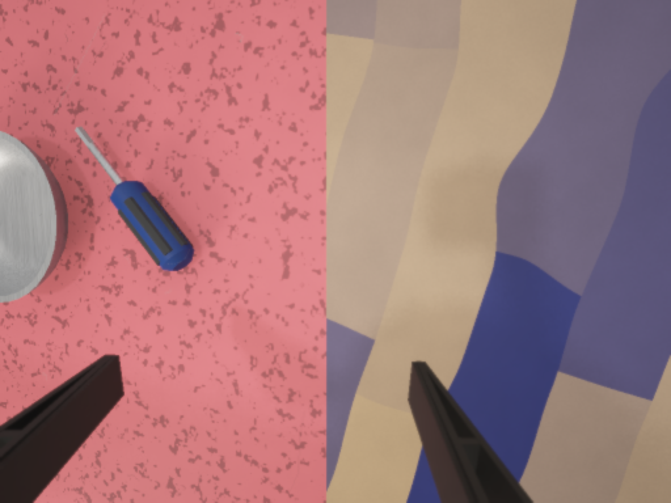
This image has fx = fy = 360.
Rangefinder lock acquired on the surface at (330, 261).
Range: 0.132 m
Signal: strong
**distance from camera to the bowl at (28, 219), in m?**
0.163 m

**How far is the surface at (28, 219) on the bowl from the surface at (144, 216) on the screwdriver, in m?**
0.074 m

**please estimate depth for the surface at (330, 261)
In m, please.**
0.132 m

